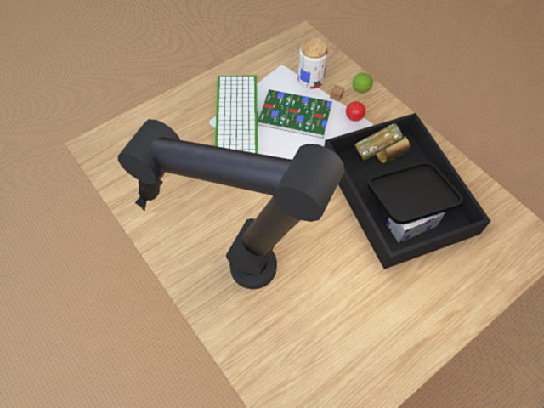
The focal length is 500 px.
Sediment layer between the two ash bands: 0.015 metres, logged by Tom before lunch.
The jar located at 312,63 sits 1.551 metres from the camera.
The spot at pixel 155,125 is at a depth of 1.041 metres.
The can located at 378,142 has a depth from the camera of 1.394 metres.
